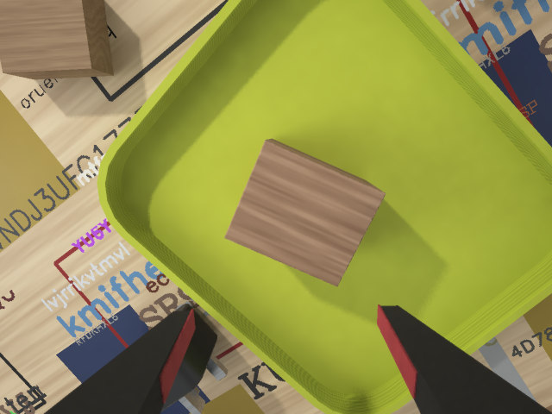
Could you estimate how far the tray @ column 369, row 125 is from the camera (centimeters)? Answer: Roughly 16.4 cm from the viewpoint.
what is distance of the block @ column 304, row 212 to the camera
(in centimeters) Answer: 13.4 cm.
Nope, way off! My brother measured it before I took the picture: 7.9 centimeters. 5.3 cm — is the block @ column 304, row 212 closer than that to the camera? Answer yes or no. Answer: No
